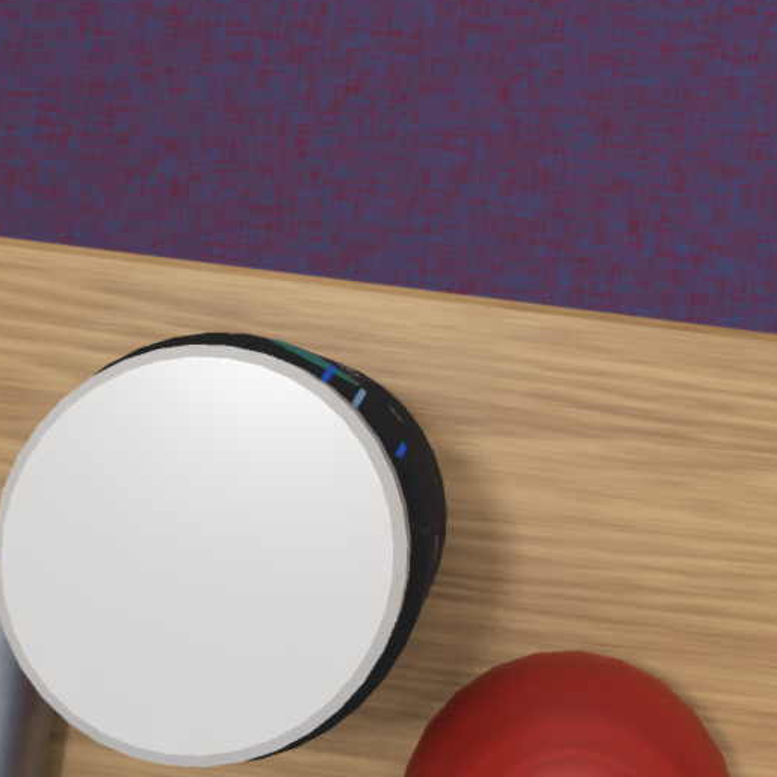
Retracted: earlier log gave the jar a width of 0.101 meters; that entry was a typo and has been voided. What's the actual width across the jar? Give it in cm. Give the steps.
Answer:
Depth ≈ 29.7 cm
Endpoints: (13, 464), (409, 634)
Size in pixels = √((409 - 13)² + (634 - 464)²) = 431 px
Focal length ≈ 1880 px
Actual size = depth × size in pixels / focal length = 29.7 × 431 / 1880 = 6.8 cm
